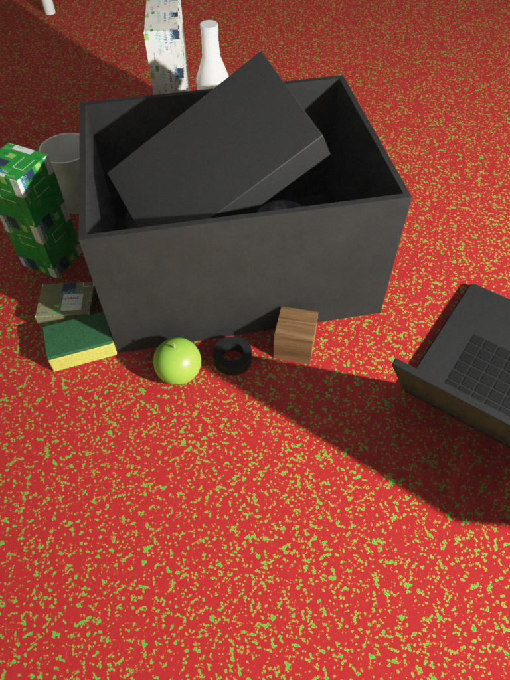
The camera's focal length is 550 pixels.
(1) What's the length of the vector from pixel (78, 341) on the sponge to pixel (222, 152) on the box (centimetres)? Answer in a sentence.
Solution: The segment joining pixel (78, 341) on the sponge and pixel (222, 152) on the box has a length of 32.6 cm.
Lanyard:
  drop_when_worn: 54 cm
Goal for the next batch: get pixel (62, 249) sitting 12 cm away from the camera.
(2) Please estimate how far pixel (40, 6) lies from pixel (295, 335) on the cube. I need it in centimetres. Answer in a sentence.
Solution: The distance from pixel (295, 335) on the cube to pixel (40, 6) is 136.2 cm.
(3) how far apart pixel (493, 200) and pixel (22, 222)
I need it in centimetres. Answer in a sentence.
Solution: The vector from pixel (493, 200) to pixel (22, 222) has a length of 80.8 cm.
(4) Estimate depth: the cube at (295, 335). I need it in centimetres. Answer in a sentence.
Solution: The range from the camera to the cube at (295, 335) is 75.4 cm.
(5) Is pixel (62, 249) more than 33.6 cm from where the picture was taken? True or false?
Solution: true
